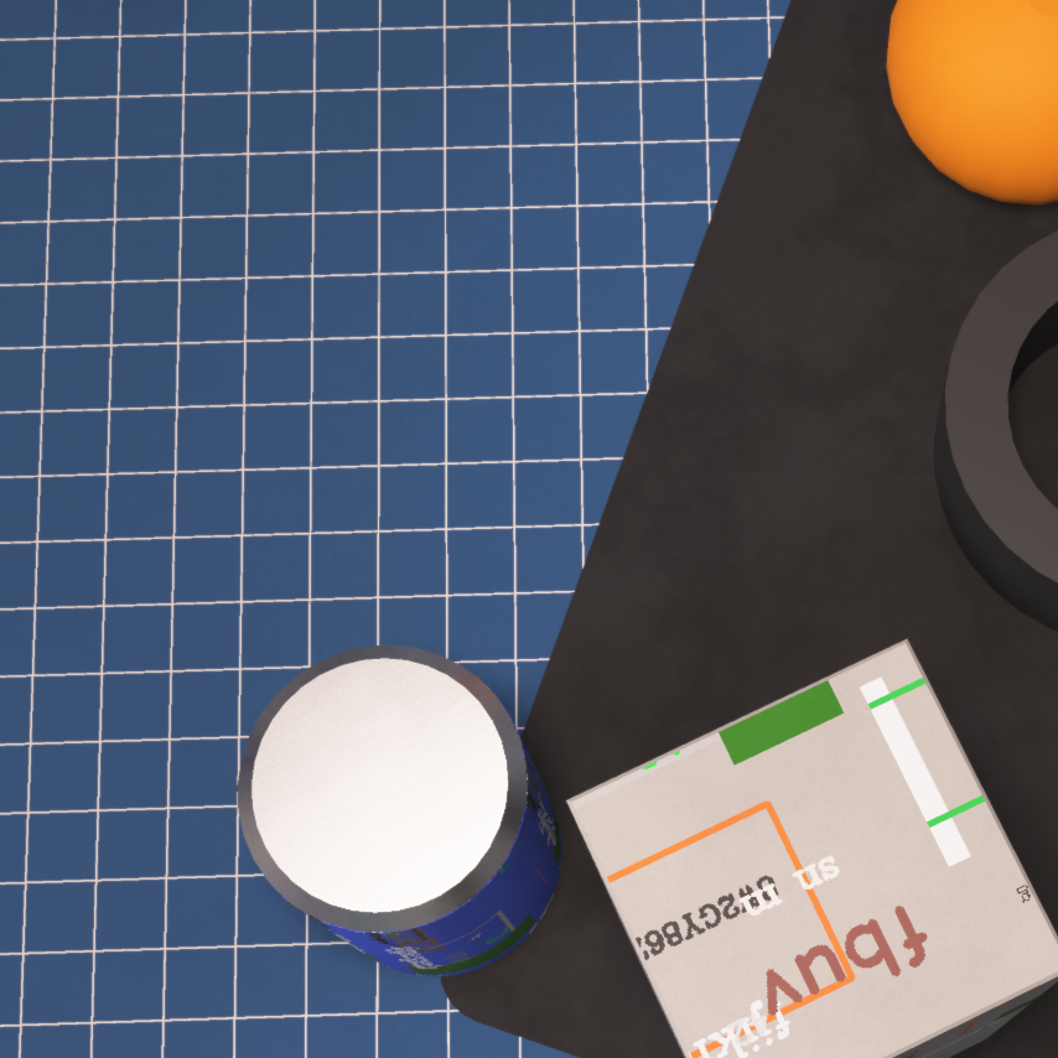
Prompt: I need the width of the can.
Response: 6.5 cm.

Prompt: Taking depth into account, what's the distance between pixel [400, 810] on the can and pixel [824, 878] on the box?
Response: 13.1 cm.

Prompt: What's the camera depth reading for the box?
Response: 52.3 cm.

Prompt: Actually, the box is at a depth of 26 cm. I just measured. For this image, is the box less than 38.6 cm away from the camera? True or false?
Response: True.

